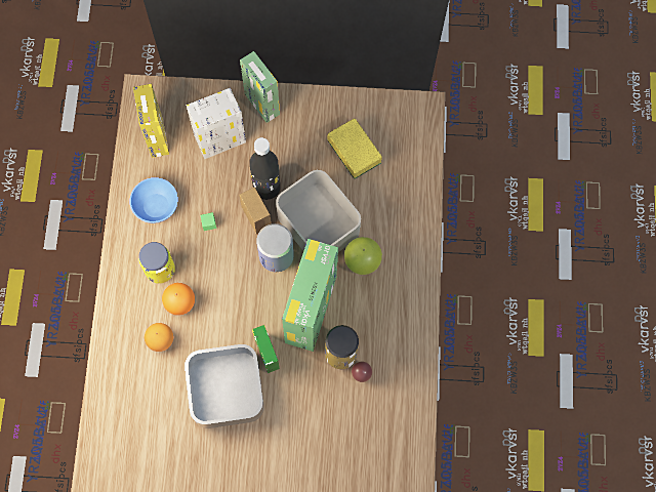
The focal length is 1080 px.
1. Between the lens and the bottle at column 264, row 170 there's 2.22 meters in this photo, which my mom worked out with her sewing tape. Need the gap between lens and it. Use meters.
2.22 meters.
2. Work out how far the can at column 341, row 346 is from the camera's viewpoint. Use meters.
2.14 meters.
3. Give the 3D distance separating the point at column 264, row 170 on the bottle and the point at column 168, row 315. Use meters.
0.37 meters.
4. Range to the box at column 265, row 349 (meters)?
2.18 meters.
